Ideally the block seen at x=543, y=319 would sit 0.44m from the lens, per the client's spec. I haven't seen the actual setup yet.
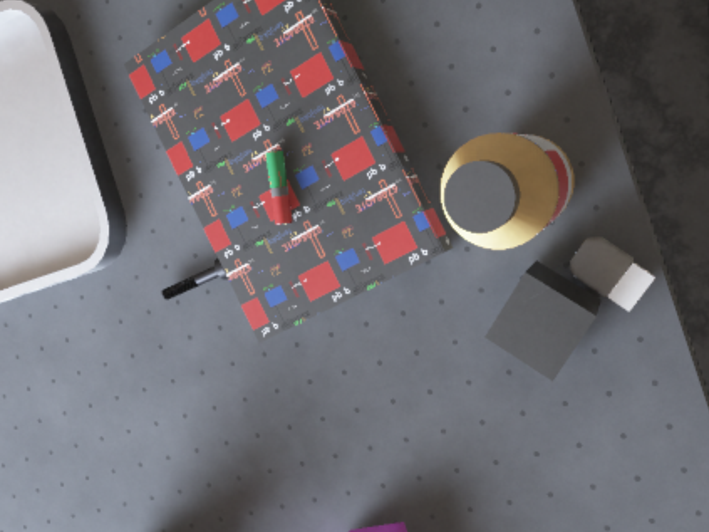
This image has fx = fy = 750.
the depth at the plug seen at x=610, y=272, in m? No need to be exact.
About 0.4m
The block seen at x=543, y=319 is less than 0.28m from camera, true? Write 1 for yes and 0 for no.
0
